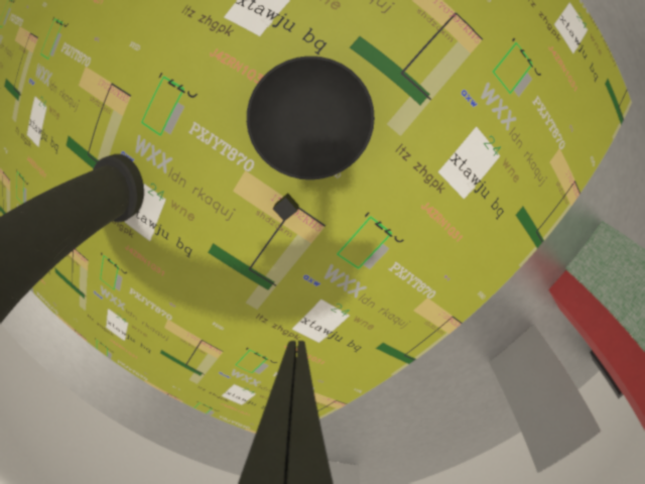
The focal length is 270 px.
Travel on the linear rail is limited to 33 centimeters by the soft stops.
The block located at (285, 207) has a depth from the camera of 27.4 centimeters.
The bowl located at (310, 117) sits 24.6 centimeters from the camera.
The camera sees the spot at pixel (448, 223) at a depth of 30 centimeters.
